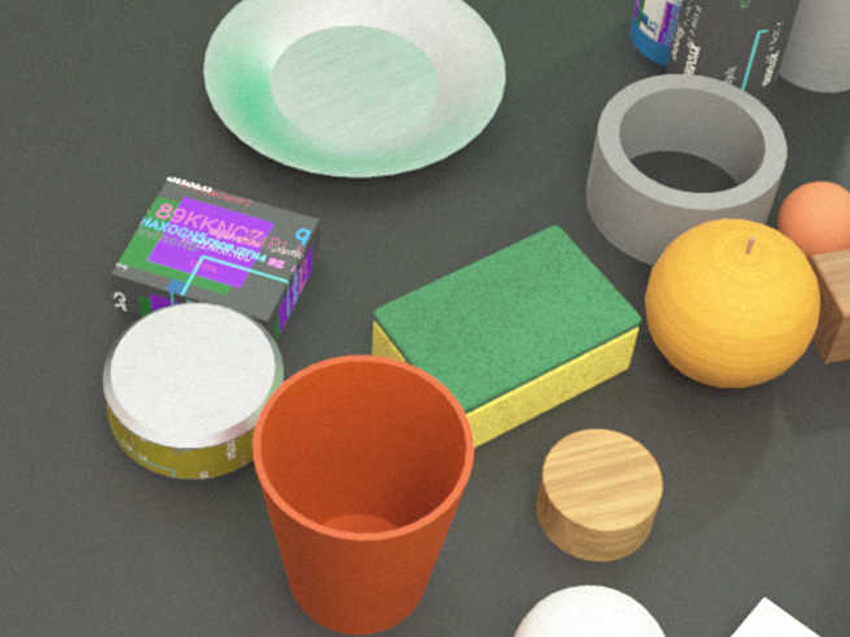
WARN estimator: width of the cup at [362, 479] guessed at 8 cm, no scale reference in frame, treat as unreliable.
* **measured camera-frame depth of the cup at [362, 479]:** 74 cm
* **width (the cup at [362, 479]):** 9 cm
